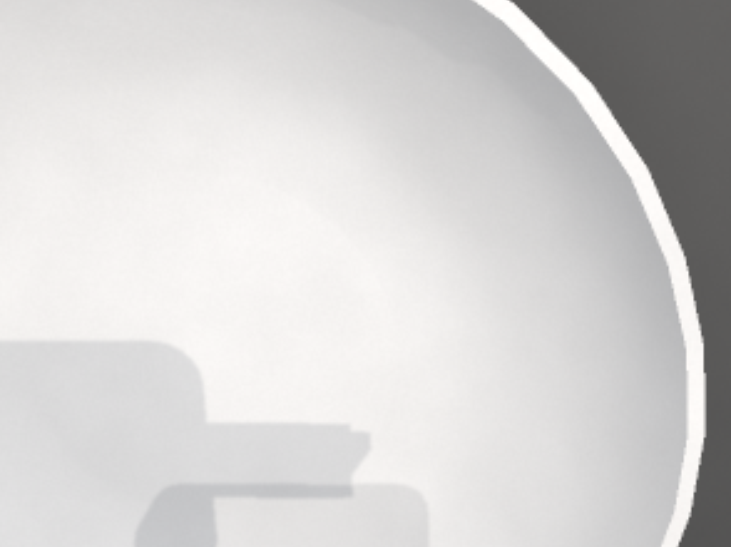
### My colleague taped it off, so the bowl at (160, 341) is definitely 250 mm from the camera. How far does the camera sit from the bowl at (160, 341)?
250 mm

